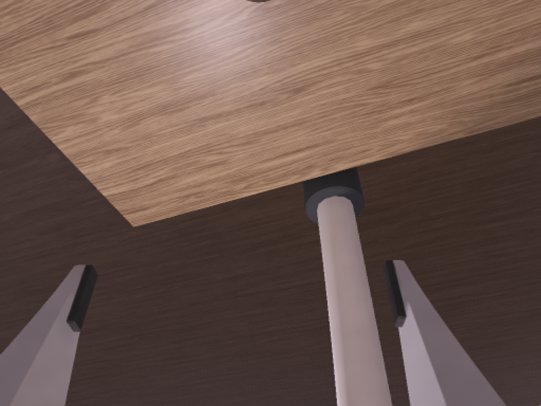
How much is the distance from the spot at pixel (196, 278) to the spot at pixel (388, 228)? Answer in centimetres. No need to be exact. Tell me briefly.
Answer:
About 98 centimetres.
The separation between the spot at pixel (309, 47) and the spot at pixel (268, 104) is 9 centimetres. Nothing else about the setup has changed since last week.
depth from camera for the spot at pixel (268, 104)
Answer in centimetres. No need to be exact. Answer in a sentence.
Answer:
It's 56 centimetres away.
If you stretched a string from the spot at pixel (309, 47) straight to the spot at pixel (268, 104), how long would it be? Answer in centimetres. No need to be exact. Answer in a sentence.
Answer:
I get 9 centimetres.
